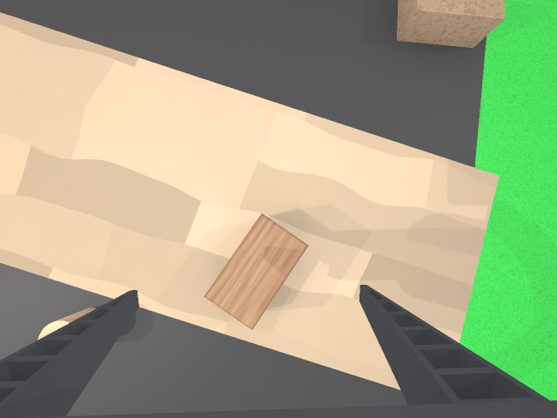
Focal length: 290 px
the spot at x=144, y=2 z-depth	28.4 cm
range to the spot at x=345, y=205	27.2 cm
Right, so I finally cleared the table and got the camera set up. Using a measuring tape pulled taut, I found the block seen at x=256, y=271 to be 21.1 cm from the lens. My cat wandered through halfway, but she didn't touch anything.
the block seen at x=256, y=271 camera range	21.1 cm
